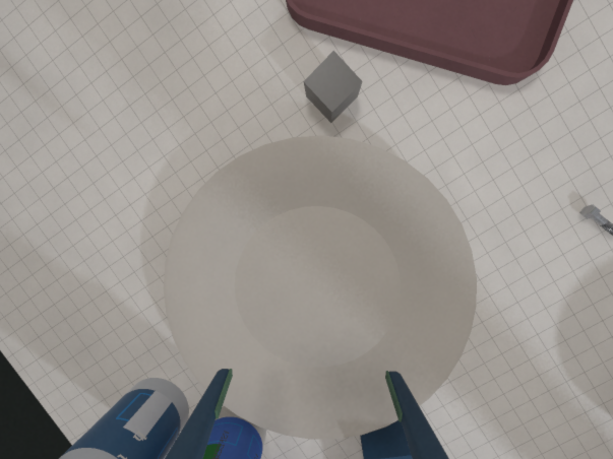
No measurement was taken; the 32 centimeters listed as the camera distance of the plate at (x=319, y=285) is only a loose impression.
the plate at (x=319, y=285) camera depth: 23 centimeters
